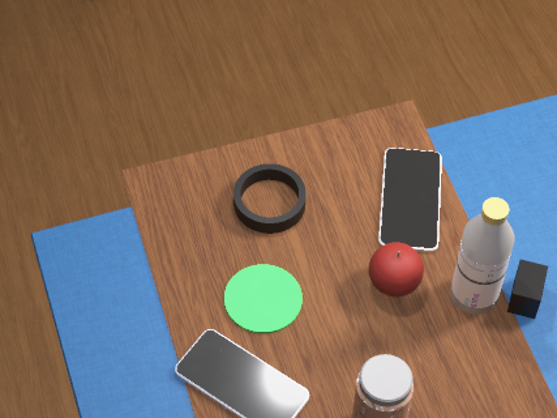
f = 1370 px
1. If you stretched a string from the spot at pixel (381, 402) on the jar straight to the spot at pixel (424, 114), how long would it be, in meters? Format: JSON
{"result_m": 1.52}
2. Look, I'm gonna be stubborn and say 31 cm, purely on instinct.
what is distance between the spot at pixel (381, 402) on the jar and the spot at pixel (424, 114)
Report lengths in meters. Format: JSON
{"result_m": 1.52}
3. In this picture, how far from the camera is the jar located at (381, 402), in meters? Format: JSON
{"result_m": 1.5}
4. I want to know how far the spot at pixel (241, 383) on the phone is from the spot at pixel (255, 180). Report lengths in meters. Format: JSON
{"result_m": 0.3}
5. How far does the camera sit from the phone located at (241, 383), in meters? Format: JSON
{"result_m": 1.64}
